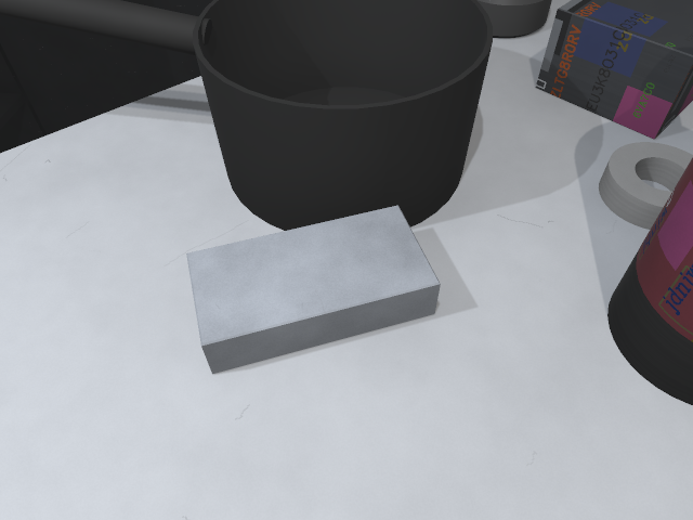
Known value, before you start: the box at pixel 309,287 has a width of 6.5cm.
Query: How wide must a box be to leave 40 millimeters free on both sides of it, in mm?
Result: 145
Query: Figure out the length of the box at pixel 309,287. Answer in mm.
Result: 120
